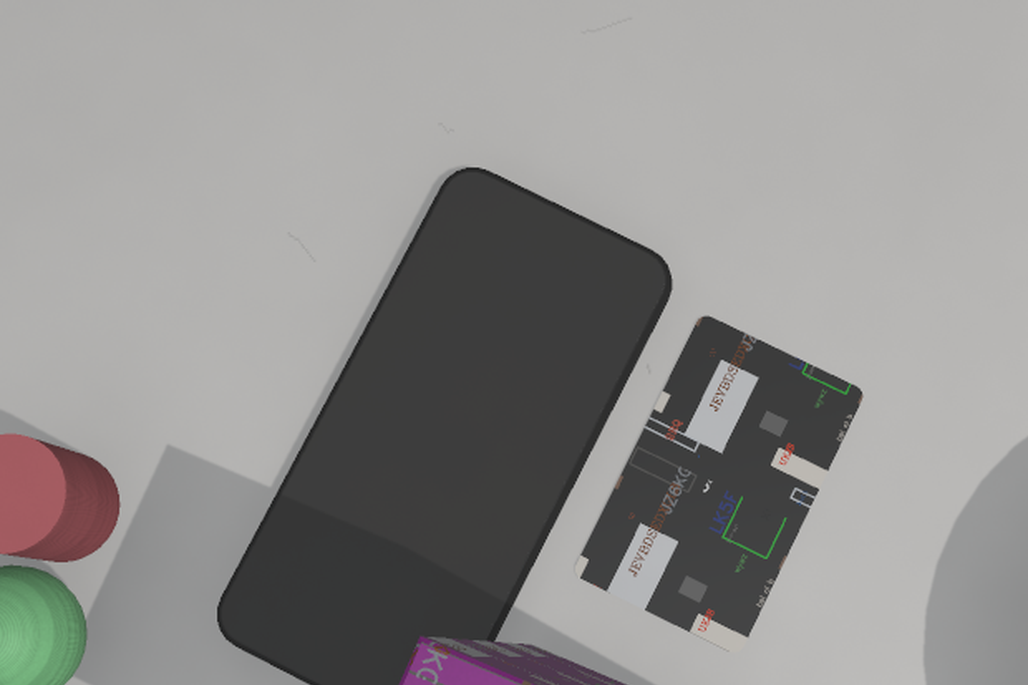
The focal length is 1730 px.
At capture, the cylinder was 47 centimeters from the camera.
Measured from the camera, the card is 51 centimeters away.
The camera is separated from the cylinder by 47 centimeters.
